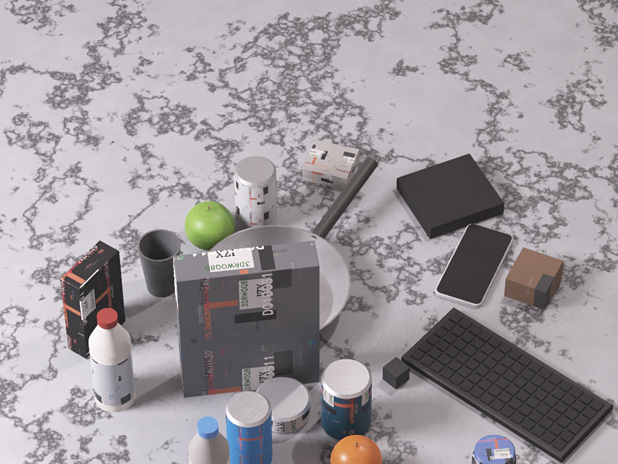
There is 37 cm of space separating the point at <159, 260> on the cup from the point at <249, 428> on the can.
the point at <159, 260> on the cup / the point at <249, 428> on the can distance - 37 cm.
